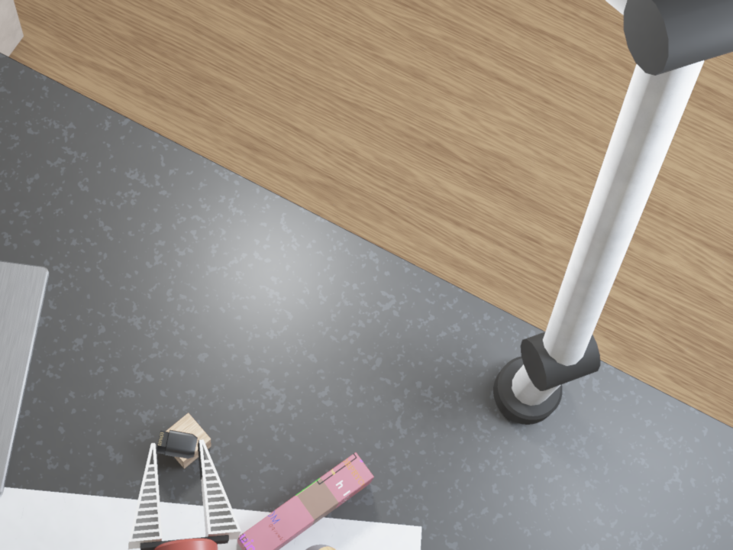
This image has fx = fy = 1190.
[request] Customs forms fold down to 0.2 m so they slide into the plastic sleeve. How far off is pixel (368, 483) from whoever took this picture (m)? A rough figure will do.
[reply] 1.5 m
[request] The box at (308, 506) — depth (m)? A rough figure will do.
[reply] 1.5 m
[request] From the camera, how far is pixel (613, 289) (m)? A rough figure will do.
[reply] 2.6 m
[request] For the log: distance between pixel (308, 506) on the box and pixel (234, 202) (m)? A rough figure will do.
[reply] 0.4 m
